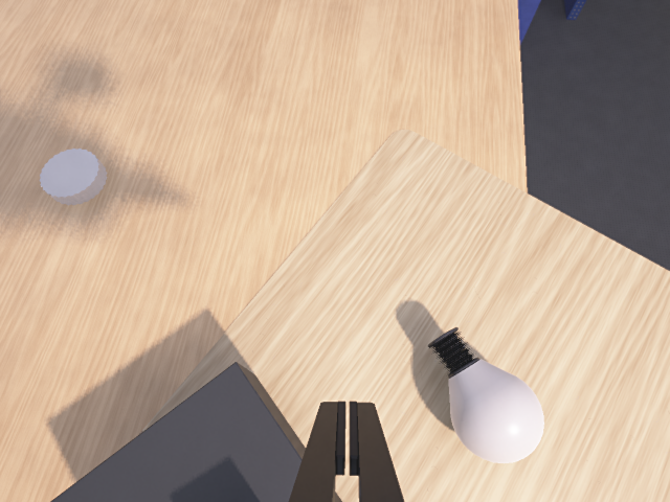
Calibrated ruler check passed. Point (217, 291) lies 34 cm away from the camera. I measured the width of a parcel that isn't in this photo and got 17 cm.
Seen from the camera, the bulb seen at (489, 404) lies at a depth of 25.1 cm.
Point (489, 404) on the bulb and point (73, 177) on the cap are 38 cm apart.
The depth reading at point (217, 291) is 34 cm.
